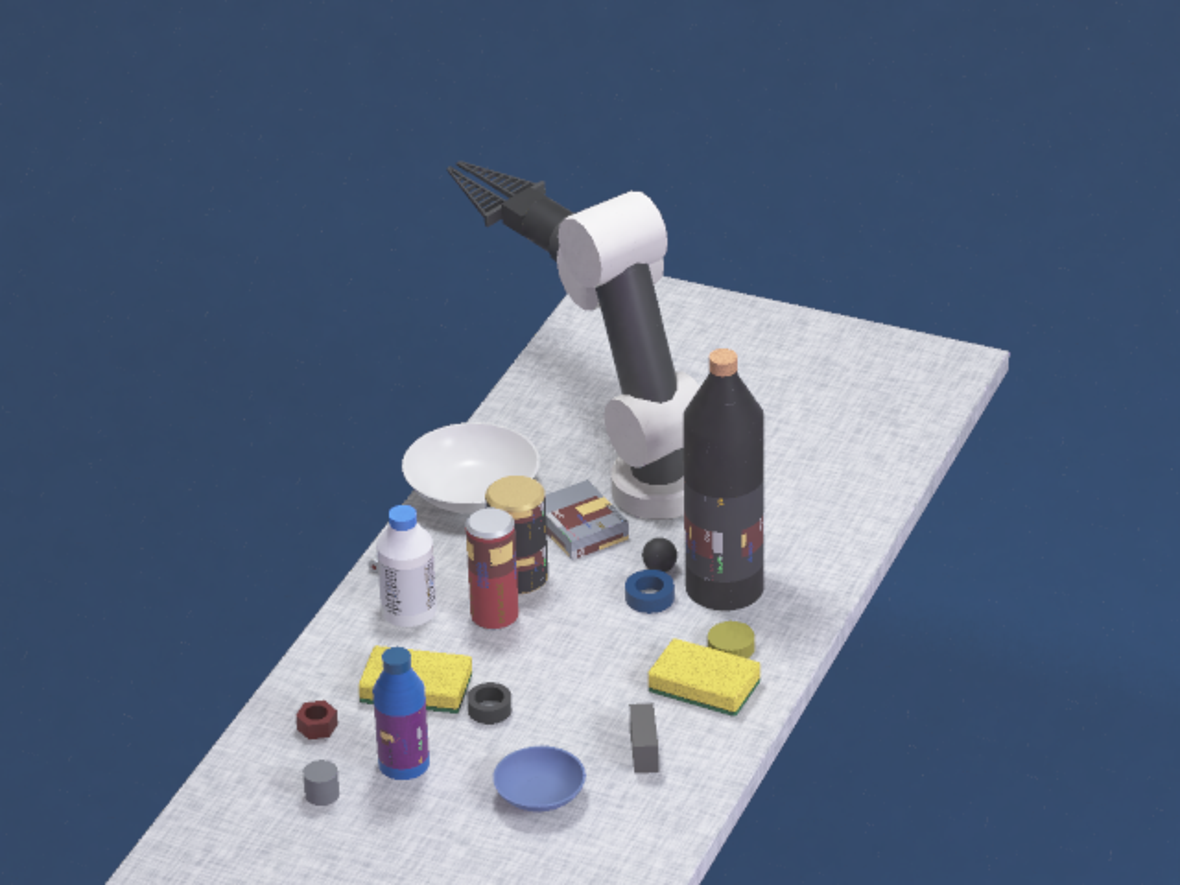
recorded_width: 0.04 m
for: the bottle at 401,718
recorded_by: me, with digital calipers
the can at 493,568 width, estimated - 0.04 m
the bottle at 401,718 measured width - 0.04 m
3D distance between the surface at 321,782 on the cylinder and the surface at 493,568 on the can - 0.26 m
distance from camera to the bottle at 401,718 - 3.05 m
